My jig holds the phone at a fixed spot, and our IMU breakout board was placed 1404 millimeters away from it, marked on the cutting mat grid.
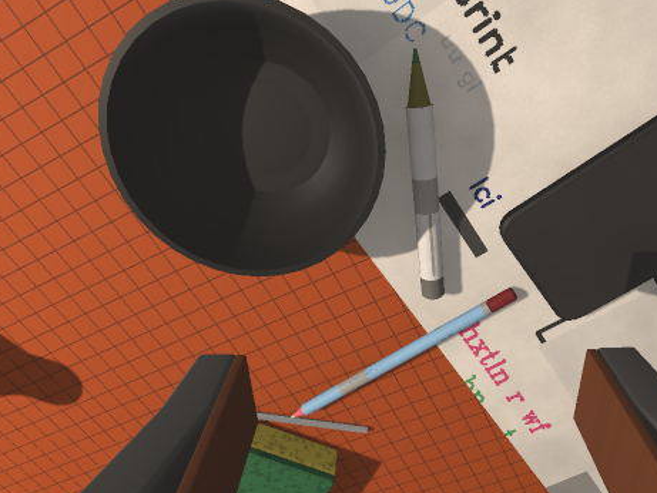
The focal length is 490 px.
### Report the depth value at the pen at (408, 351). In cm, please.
25.9

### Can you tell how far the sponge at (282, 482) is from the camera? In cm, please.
28.8

